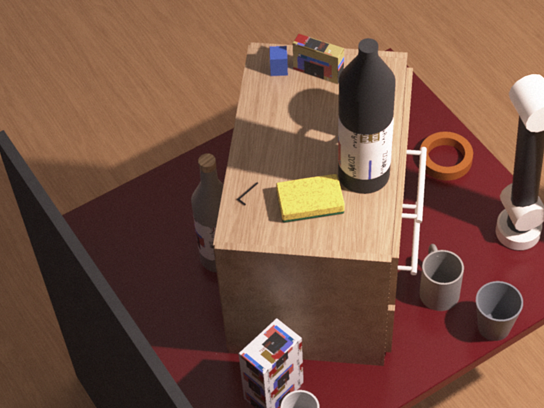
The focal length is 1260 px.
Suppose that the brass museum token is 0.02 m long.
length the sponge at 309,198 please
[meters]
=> 0.1 m
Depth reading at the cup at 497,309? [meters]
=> 2.36 m
